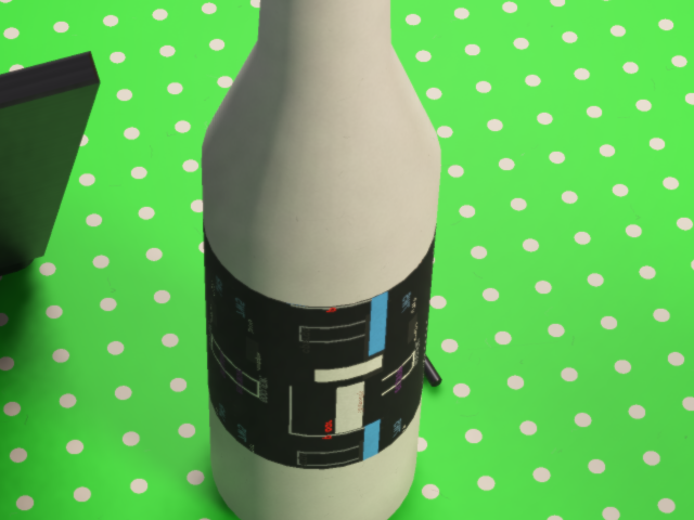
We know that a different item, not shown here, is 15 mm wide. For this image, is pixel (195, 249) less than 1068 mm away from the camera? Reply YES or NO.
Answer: YES
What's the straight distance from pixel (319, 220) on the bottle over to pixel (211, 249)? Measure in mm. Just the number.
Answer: 44
